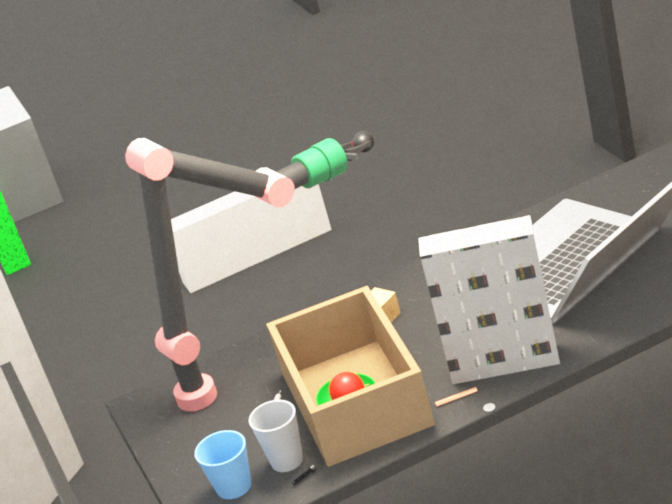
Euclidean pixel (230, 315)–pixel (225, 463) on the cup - 168 centimeters
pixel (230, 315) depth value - 427 centimeters
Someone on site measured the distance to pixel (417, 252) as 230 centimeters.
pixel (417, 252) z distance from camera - 230 centimeters
